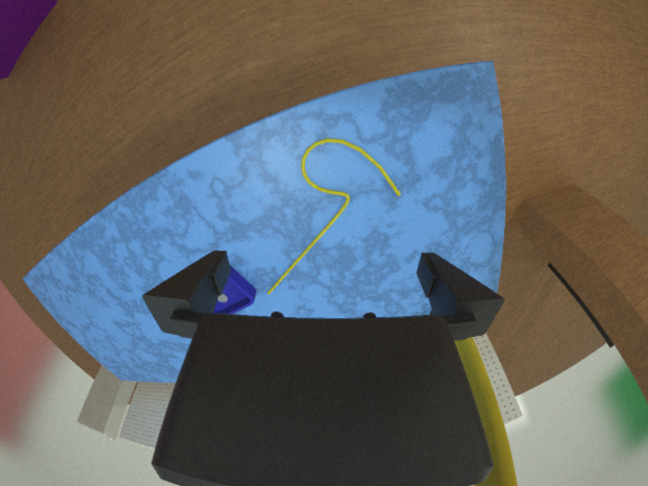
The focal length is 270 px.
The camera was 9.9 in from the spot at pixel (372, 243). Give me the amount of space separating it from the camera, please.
9.9 in
